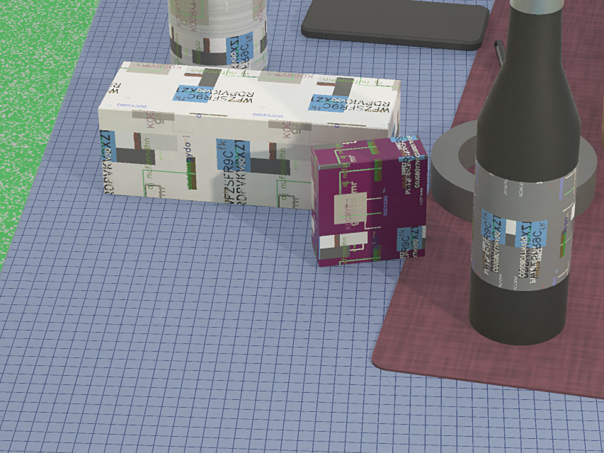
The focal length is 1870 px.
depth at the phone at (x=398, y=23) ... 58.7 inches
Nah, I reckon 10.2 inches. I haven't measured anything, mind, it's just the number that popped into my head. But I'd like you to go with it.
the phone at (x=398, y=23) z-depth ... 58.7 inches
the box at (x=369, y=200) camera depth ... 46.7 inches
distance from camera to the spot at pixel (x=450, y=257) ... 47.9 inches
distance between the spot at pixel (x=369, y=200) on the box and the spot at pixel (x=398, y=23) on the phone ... 13.4 inches
